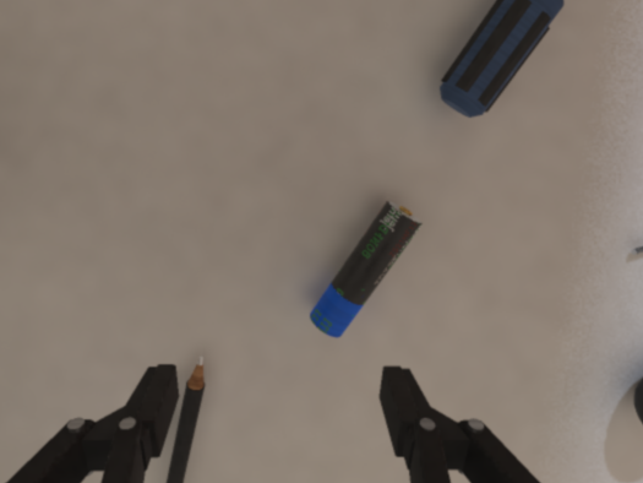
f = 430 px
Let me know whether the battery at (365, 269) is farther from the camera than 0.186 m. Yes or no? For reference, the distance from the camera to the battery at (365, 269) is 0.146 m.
No
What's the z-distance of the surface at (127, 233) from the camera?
0.146 m
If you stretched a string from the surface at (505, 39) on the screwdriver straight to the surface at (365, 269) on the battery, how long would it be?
0.078 m
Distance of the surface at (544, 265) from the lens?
0.17 m
